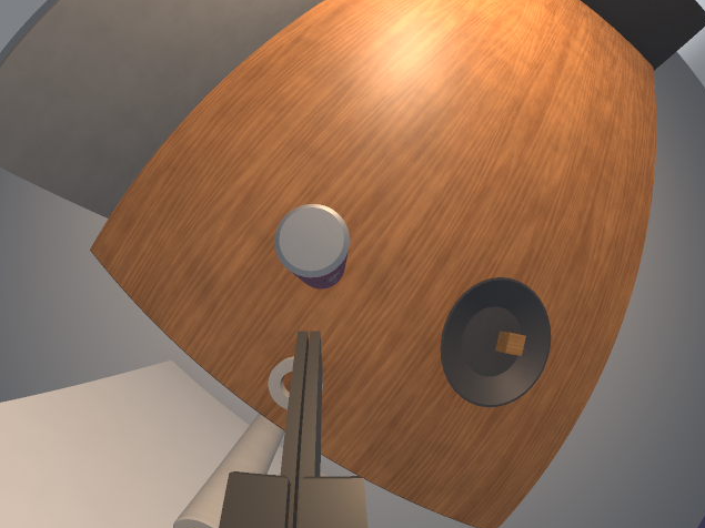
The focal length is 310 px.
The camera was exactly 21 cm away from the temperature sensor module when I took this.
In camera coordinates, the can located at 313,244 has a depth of 20.9 cm.
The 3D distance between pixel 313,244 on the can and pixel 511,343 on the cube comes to 25.3 cm.
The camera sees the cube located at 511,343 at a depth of 31.2 cm.
